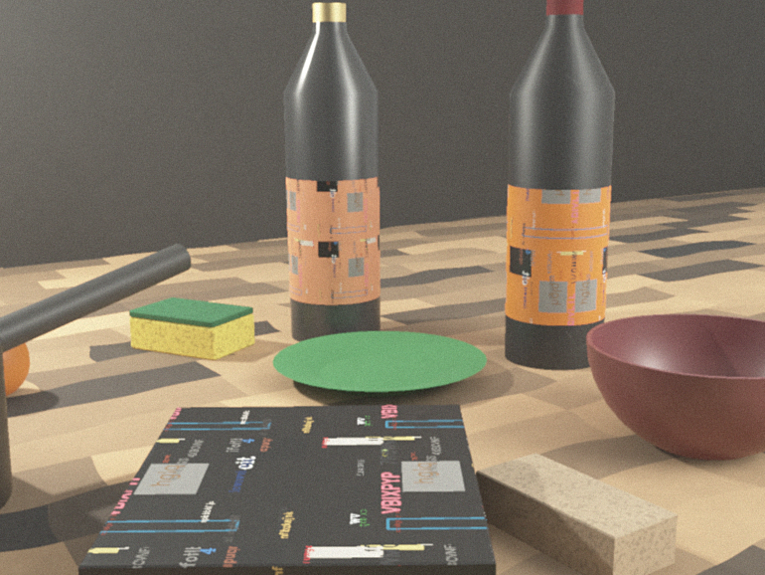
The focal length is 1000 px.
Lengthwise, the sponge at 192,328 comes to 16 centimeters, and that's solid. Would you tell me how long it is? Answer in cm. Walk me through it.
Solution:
Physical size = 16.0 cm (your figure)
No estimate is needed, so the answer is 16.0 cm.
